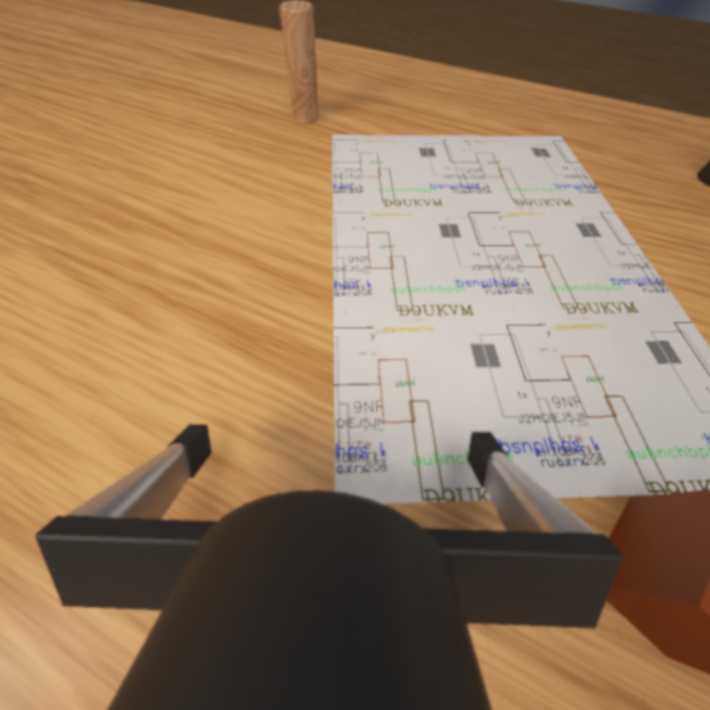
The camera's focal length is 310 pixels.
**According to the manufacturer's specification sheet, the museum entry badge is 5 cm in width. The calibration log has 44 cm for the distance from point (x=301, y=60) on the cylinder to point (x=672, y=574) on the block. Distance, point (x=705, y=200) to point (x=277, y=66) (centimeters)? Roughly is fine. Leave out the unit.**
52

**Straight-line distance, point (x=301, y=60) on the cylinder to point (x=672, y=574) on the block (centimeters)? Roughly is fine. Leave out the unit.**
44

